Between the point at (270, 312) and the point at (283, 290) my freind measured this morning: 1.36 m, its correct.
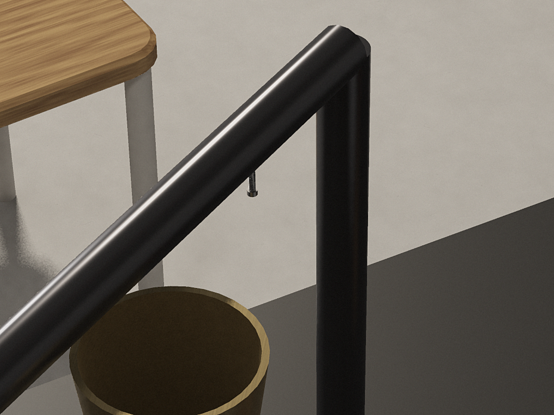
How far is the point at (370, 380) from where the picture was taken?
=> approx. 1.259 m
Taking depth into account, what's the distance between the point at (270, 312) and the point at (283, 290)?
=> 1.36 m
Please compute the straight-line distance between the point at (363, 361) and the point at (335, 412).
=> approx. 0.032 m
